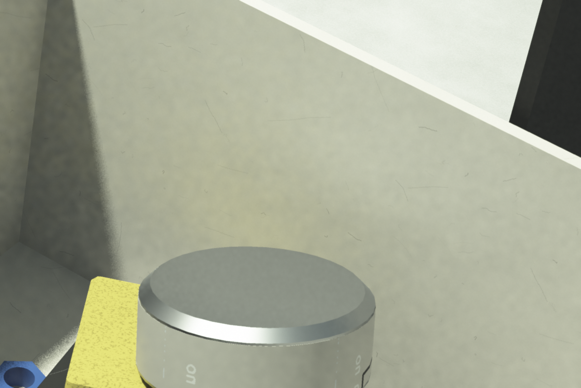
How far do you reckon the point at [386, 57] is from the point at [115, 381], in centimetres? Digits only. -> 37.3
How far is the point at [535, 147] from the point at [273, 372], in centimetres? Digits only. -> 12.4
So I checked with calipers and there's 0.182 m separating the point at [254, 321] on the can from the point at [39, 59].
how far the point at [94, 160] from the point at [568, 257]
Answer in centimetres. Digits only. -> 20.3
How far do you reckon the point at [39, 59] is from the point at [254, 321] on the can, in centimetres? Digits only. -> 18.2
